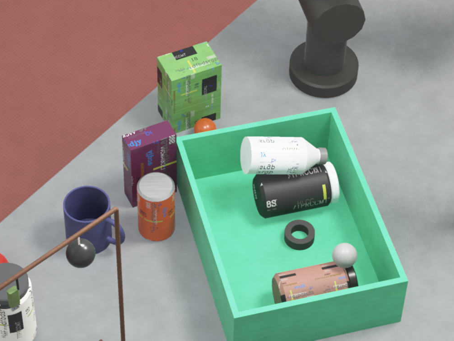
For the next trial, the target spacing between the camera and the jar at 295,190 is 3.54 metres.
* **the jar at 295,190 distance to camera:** 2.76 metres
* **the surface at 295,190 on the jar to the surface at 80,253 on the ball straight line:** 0.63 metres
